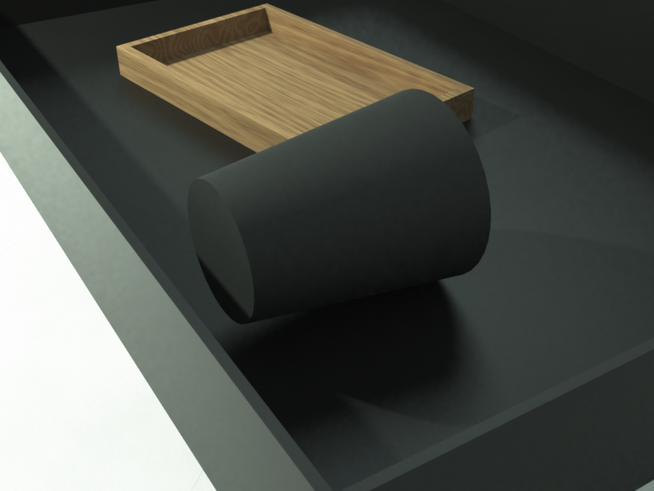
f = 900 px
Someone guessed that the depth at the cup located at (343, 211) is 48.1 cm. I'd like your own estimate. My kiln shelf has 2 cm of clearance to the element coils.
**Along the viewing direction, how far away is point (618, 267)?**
44.9 cm.

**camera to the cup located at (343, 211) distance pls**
36.6 cm.

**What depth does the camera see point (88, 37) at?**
70.8 cm.

